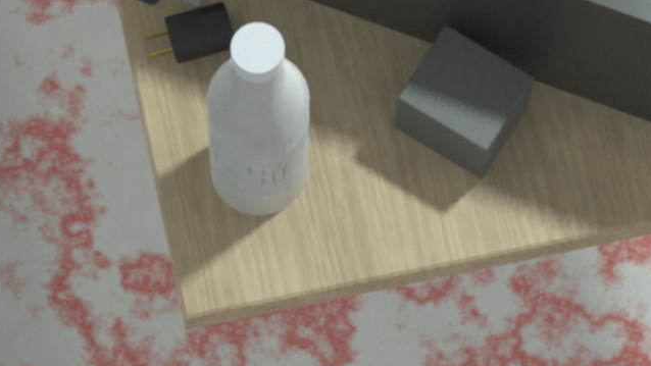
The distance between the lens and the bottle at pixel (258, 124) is 2.17 m.
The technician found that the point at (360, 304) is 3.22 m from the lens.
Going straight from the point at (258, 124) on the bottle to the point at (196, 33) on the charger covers 0.18 m.
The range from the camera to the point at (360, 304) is 3.22 m.
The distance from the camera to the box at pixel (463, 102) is 2.27 m.
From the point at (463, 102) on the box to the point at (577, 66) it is 0.08 m.
